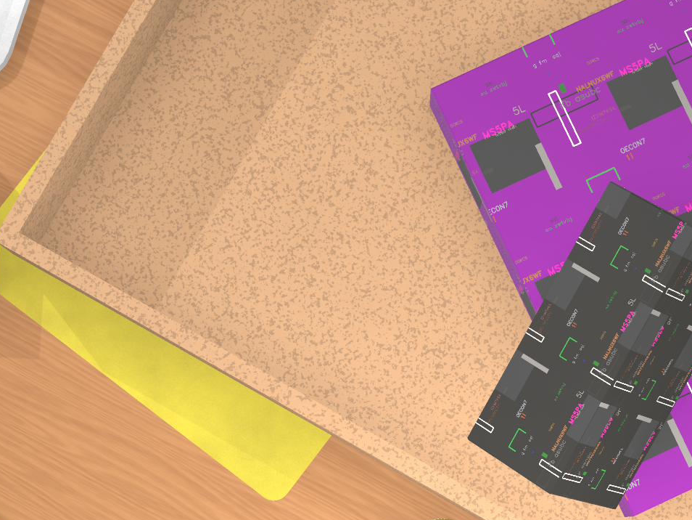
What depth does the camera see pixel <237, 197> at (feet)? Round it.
5 ft
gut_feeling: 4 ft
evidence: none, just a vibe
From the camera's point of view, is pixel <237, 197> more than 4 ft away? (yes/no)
yes
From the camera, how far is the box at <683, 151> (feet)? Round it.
5 ft
